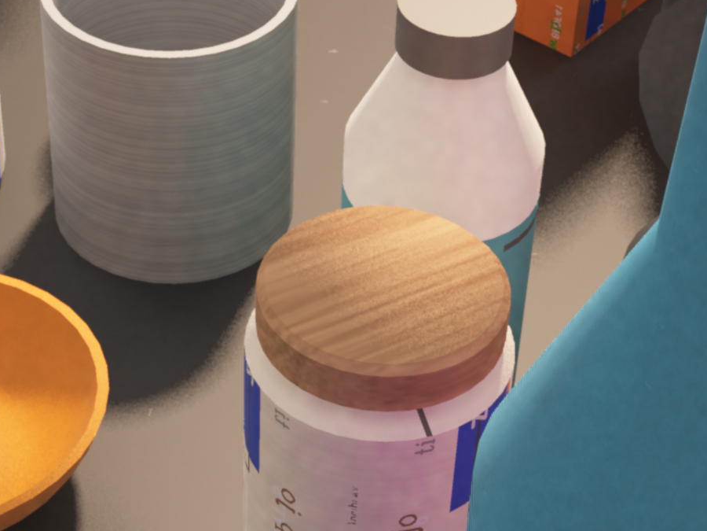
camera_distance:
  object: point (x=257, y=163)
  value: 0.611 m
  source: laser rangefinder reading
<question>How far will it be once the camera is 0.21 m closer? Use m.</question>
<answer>That would be 0.401 m.</answer>
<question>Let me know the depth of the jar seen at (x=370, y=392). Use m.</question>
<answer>0.446 m from the camera.</answer>
